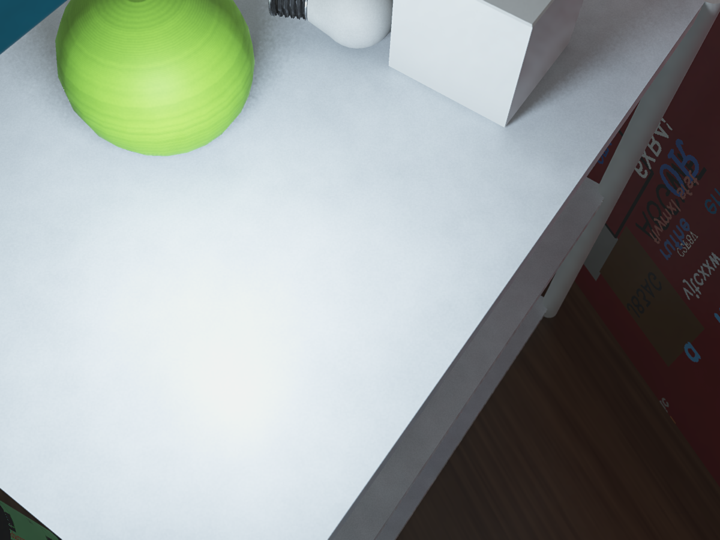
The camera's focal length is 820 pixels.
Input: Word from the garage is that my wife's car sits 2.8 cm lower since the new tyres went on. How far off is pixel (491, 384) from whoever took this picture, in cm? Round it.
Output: 65 cm.
